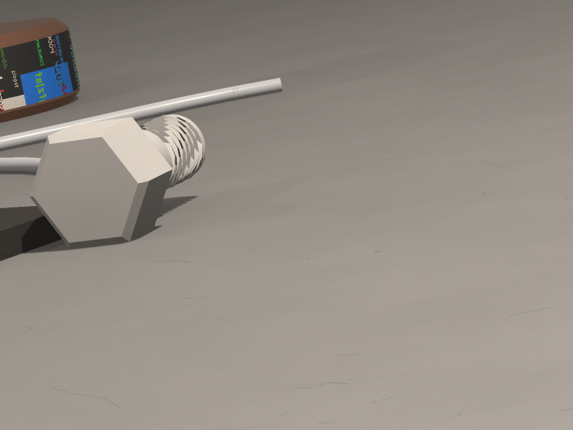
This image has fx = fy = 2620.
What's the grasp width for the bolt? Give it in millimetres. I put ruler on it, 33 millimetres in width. 33 millimetres
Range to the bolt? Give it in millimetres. About 701 millimetres
